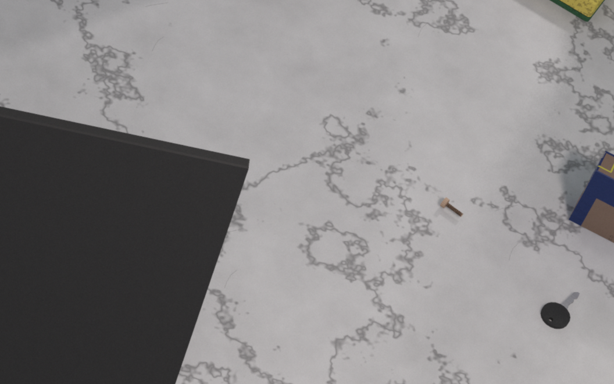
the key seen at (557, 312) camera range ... 1.75 m.
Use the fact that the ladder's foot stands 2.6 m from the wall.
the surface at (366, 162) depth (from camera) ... 1.81 m.
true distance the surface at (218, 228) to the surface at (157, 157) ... 0.08 m.
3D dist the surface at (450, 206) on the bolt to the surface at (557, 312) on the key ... 0.14 m.
